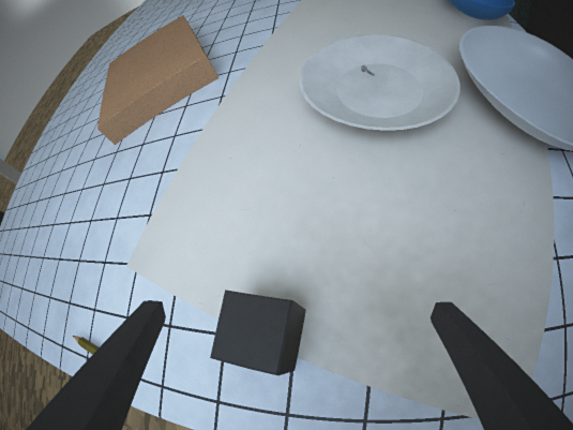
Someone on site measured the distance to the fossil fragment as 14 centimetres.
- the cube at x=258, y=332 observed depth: 14.3 centimetres
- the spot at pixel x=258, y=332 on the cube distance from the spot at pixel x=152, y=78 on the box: 33.6 centimetres
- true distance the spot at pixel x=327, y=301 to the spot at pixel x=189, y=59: 31.9 centimetres
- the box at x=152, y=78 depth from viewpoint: 31.4 centimetres
